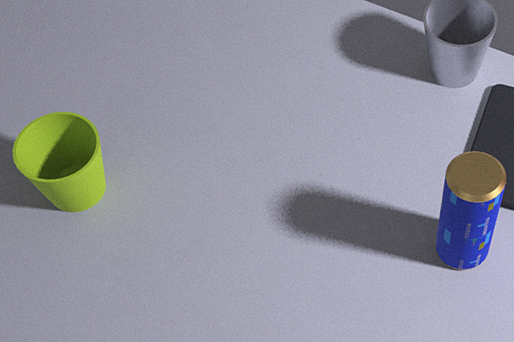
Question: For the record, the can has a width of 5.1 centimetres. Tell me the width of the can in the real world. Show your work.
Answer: Real size = 5.1 cm (as stated)
So the width is 5.1 cm.
